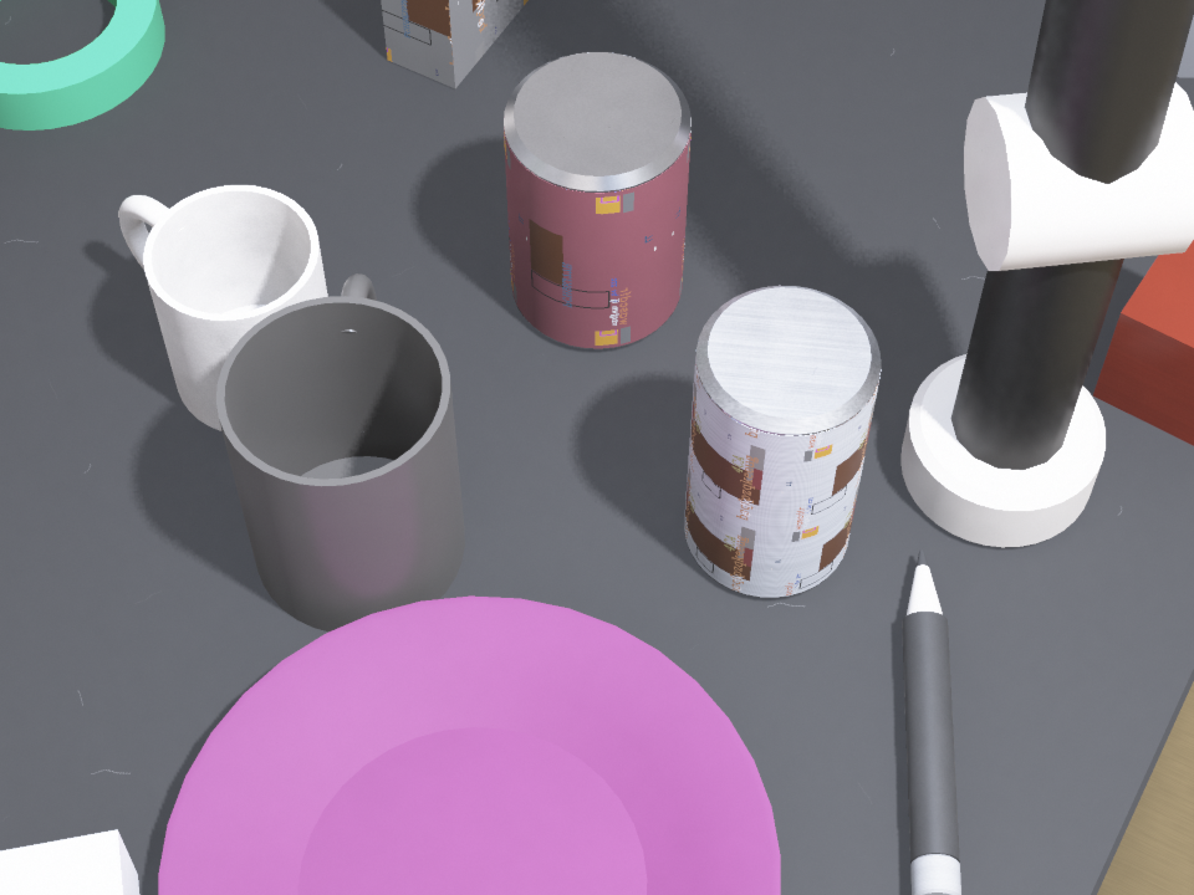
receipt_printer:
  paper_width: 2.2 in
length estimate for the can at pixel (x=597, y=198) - 4.9 in.
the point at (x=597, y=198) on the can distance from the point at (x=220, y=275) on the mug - 6.9 in.
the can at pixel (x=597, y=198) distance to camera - 32.3 in.
